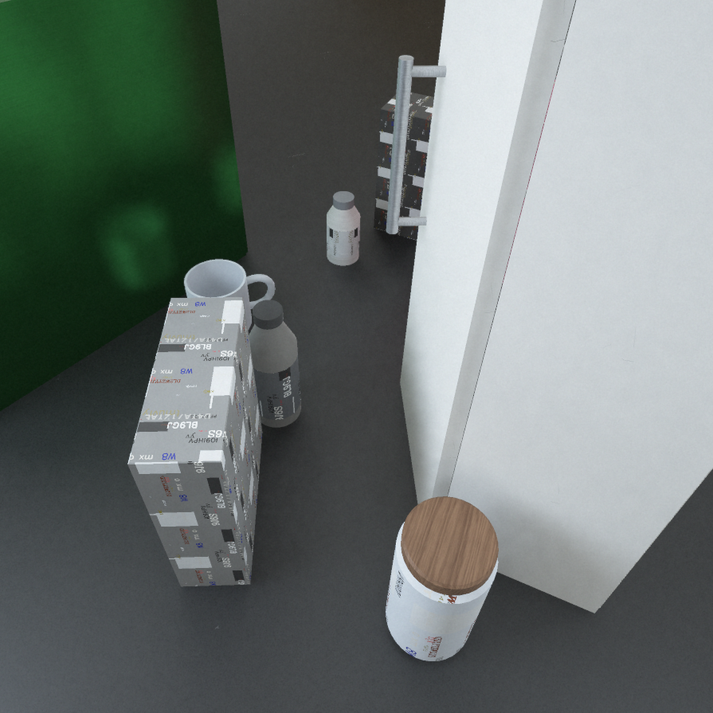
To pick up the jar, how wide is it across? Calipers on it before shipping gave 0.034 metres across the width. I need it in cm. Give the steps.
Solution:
Real span ≈ 3.4 cm, as given
Answer: 3.4 cm
